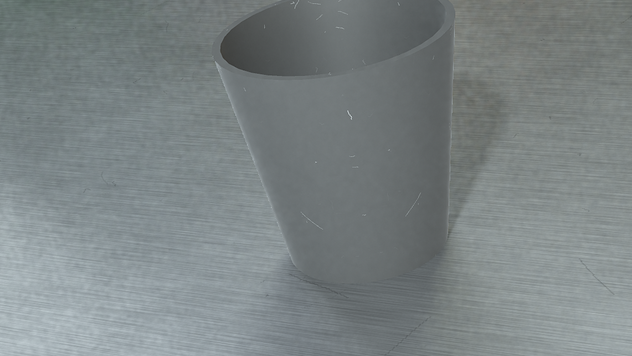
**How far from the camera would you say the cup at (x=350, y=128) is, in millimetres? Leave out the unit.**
446

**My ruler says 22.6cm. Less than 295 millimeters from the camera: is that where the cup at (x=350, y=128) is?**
yes

